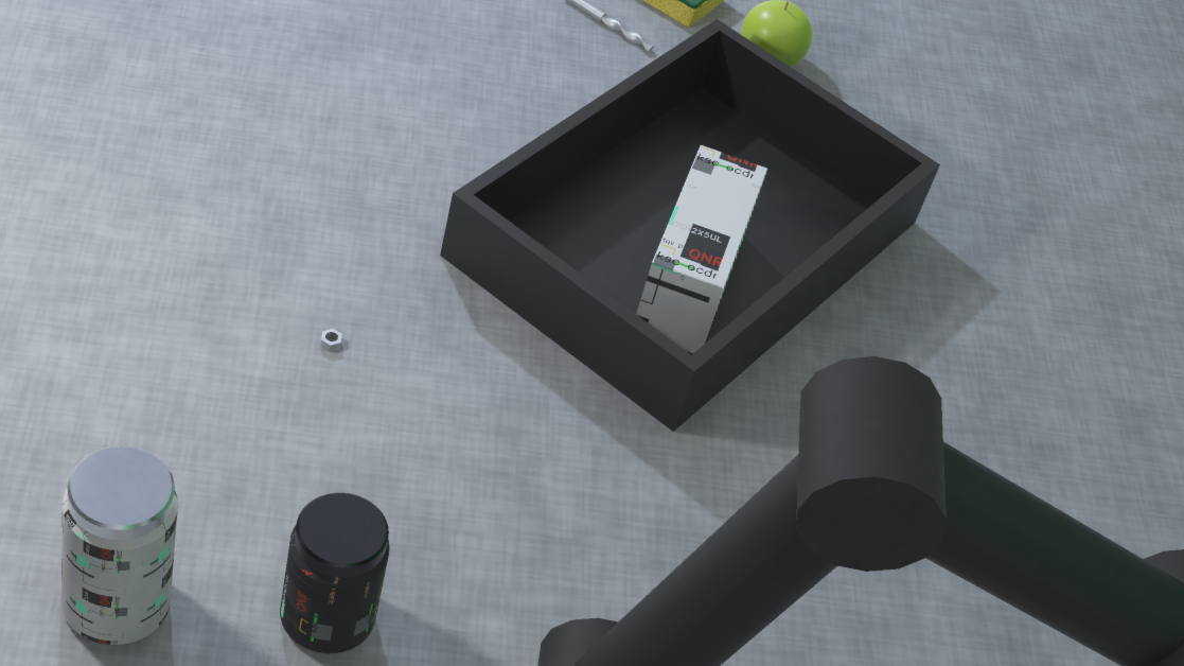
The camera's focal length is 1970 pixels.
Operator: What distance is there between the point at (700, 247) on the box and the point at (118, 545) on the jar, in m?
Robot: 0.57 m.
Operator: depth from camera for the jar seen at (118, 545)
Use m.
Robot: 1.28 m.
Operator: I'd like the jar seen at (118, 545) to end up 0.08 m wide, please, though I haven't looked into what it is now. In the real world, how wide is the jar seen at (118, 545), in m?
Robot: 0.07 m.
